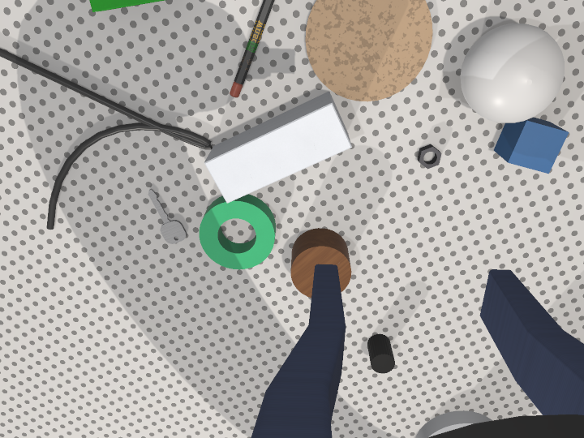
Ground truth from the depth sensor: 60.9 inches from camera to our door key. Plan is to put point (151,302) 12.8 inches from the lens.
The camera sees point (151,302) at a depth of 19.3 inches.
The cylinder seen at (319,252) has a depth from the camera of 16.8 inches.
